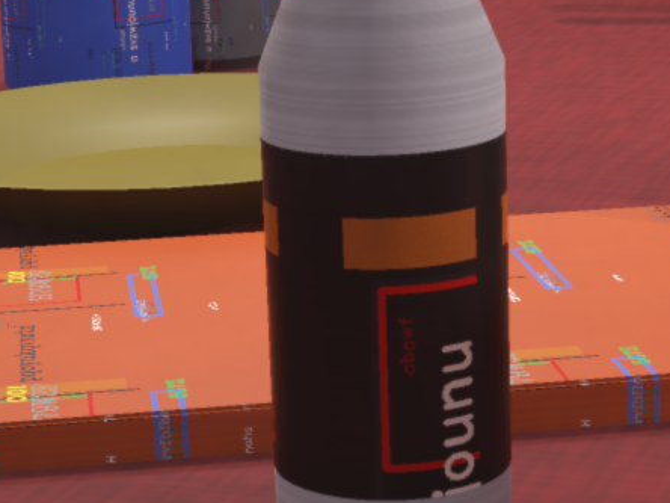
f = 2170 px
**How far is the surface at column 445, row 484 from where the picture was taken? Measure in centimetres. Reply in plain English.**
The surface at column 445, row 484 is at a depth of 42.7 centimetres.

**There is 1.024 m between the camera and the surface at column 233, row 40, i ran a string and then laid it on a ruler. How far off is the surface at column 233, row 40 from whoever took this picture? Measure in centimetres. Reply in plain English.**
The depth of the surface at column 233, row 40 is 102.4 centimetres.

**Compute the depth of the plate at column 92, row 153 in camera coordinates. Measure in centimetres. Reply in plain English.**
The camera depth at the plate at column 92, row 153 is 82.7 centimetres.

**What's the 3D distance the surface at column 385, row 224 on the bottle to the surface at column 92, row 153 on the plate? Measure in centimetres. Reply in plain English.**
The distance from the surface at column 385, row 224 on the bottle to the surface at column 92, row 153 on the plate is 42.8 centimetres.

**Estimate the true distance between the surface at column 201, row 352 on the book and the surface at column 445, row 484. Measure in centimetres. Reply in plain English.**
Straight-line distance, the surface at column 201, row 352 on the book to the surface at column 445, row 484: 12.7 centimetres.

